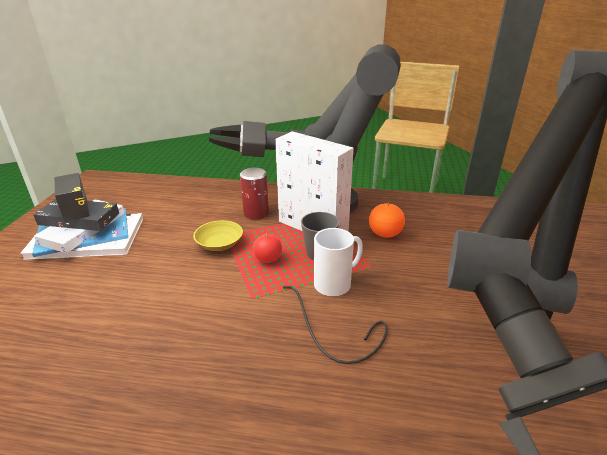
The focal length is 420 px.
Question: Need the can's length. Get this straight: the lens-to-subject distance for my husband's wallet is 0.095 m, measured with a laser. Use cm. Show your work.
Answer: Depth ≈ 107.3 cm
Edges: (252, 168), (257, 220)
Apparent size = √((257 - 252)² + (220 - 168)²) = 52 px
Real size = depth × apparent size / focal length = 107.3 × 52 / 420 = 13.3 cm
